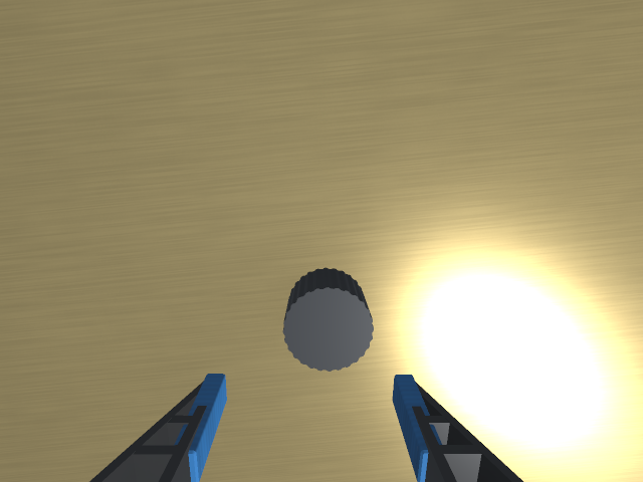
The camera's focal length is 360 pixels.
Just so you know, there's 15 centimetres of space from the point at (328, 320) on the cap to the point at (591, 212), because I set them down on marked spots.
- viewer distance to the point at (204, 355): 20 centimetres
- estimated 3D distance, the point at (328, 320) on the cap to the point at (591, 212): 15 centimetres
